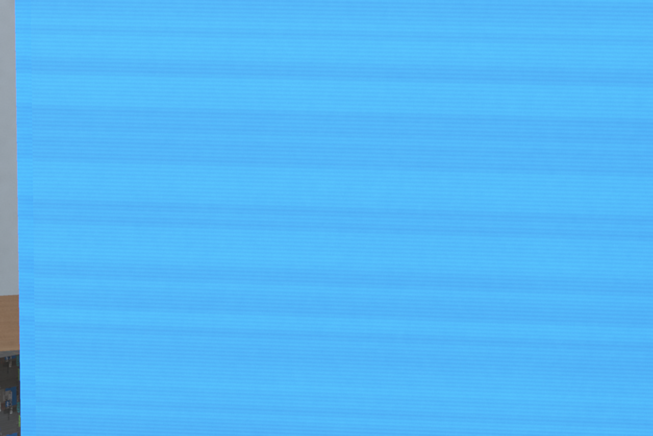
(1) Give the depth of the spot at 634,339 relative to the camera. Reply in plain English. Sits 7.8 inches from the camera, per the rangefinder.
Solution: The camera depth at the spot at 634,339 is 7.8 inches.
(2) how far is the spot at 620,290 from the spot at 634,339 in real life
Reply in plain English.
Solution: The 3D distance between the spot at 634,339 and the spot at 620,290 comes to 0.3 inches.
